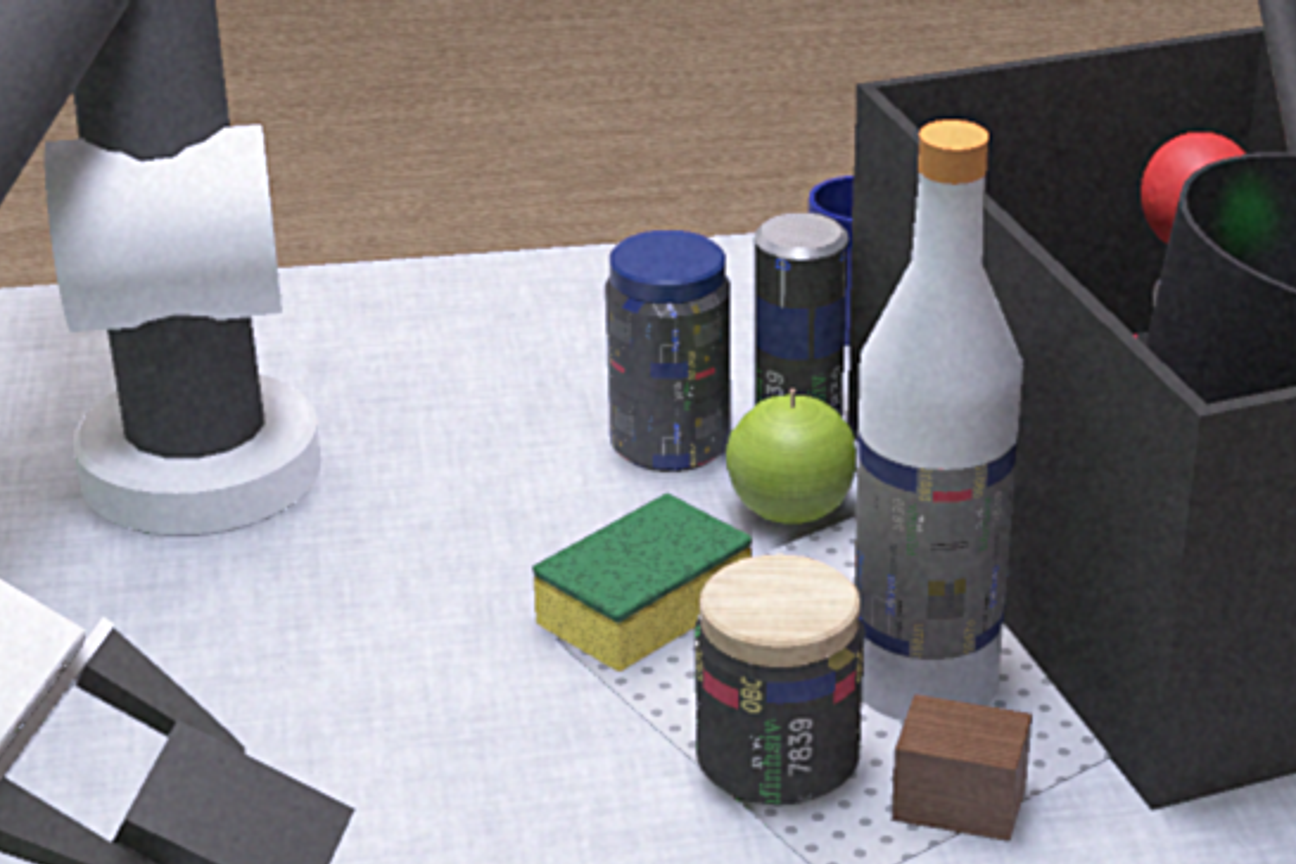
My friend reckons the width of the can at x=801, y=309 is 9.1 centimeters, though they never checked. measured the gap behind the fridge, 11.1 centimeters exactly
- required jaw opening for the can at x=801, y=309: 5 centimeters.
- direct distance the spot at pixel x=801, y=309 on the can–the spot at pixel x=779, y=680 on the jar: 32.5 centimeters.
